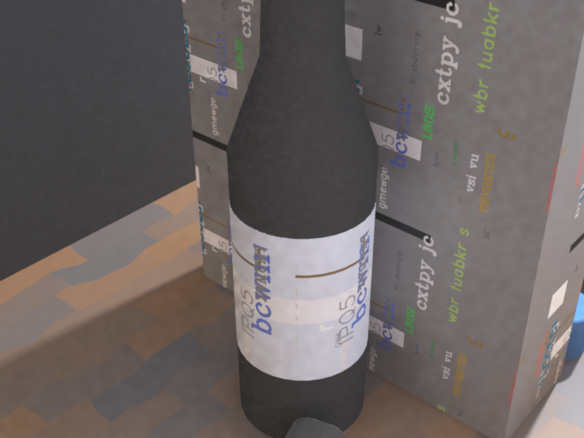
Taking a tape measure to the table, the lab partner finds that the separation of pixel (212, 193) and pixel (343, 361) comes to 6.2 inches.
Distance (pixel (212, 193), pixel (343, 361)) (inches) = 6.2
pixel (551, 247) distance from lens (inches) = 16.3
